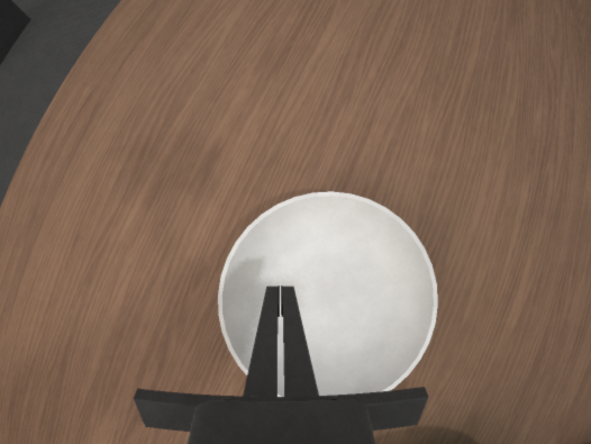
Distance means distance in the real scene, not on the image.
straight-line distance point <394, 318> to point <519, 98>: 0.243 m
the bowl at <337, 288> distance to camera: 0.259 m
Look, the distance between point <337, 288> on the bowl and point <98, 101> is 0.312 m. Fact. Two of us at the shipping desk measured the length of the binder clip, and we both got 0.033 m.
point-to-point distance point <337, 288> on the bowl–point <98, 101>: 0.312 m
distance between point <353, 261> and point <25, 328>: 0.338 m
